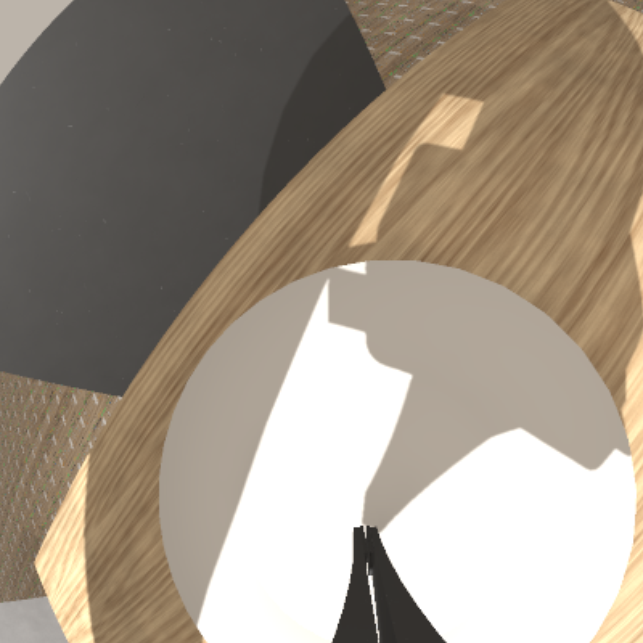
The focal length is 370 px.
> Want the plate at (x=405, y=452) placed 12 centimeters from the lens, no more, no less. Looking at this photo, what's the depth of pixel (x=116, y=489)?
about 21 centimeters
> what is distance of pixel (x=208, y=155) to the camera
about 50.8 centimeters
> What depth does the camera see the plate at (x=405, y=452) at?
about 13.9 centimeters
